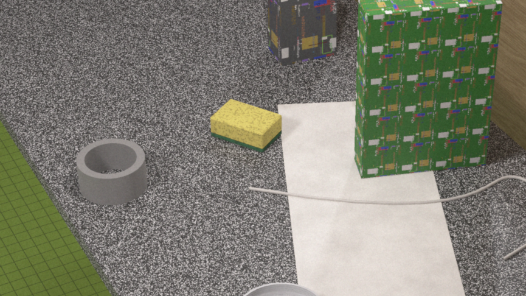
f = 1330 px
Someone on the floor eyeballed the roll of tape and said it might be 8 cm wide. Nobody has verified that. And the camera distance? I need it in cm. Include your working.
True size ≈ 9.7 cm
Edges: (78, 175), (145, 168)
Size in the image = √((145 - 78)² + (175 - 168)²) = 67 px
Distance from the camera = focal length × true size / size in the image = 1330 × 9.7 / 67 = 192.6 cm
